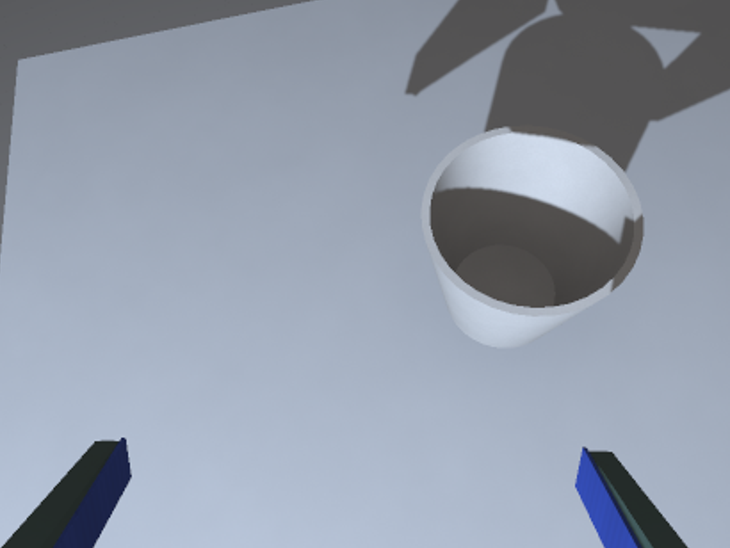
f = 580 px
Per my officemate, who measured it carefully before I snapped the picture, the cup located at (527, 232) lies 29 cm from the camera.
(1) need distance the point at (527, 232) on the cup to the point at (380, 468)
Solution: 13.6 cm
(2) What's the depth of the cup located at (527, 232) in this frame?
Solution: 29 cm
